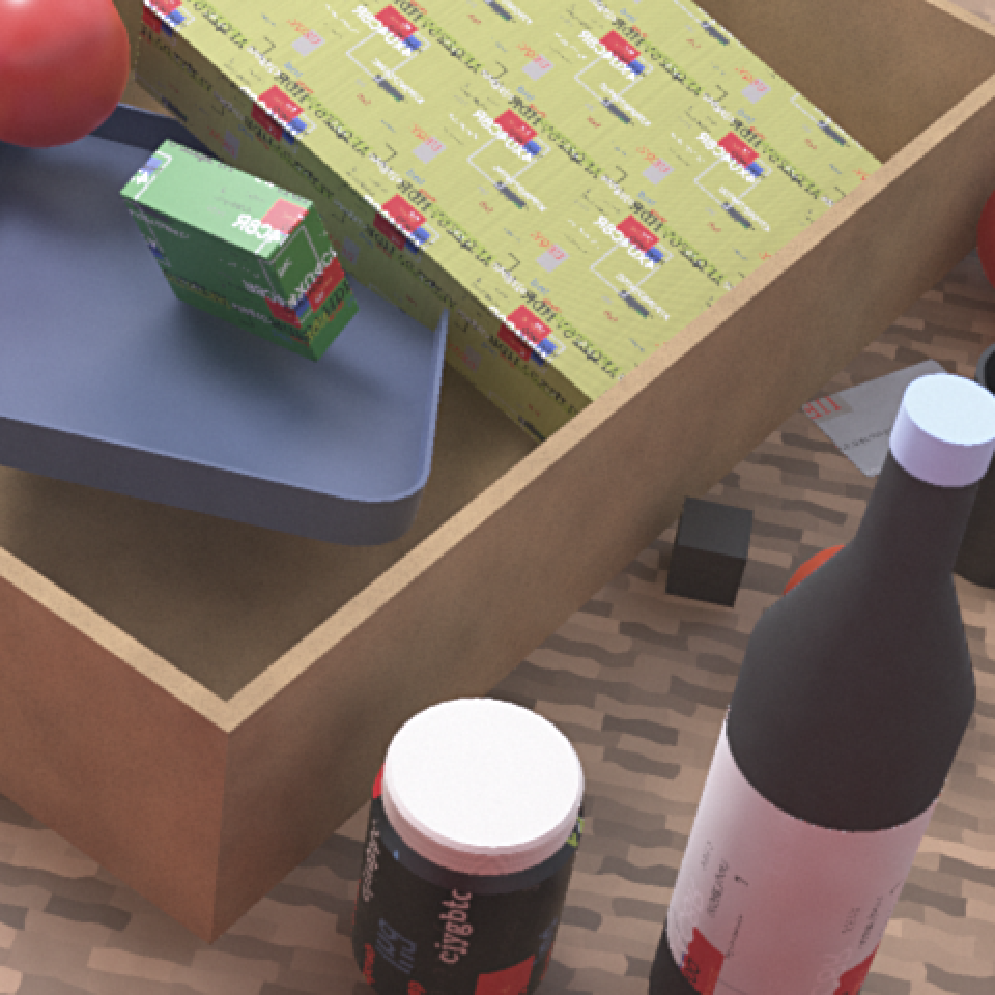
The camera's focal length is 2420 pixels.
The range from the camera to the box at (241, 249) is 96.4 cm.
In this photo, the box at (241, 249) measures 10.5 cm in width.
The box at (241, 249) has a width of 10.5 cm.
